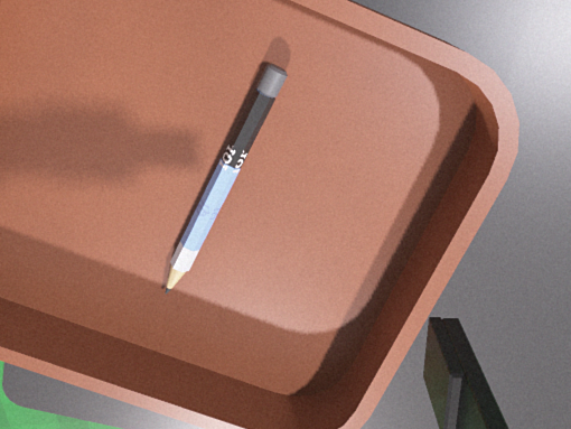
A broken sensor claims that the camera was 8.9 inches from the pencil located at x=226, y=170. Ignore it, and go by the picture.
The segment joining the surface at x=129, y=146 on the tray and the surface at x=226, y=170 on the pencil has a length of 1.5 inches.
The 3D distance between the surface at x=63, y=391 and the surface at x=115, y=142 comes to 4.8 inches.
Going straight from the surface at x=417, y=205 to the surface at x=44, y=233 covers 5.7 inches.
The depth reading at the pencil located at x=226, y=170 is 8.5 inches.
